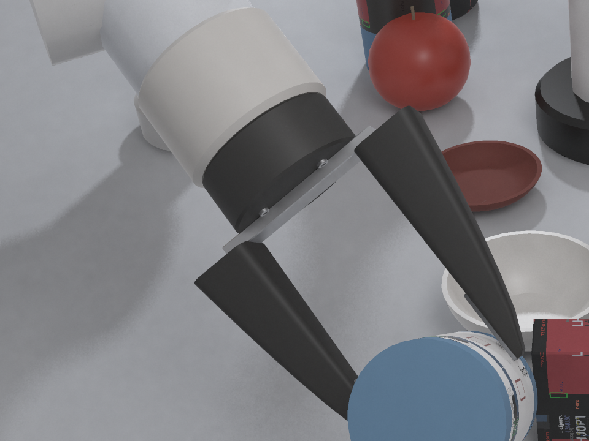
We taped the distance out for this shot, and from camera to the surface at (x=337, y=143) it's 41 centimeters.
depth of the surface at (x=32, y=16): 101 centimeters
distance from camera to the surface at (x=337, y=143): 41 centimeters
